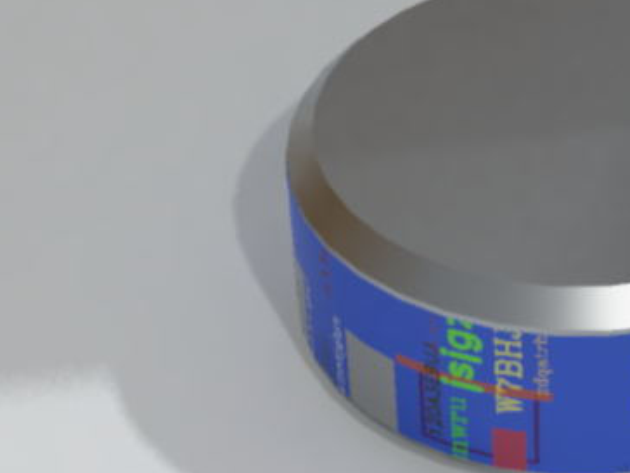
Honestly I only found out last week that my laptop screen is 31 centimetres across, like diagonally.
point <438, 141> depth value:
37.1 centimetres
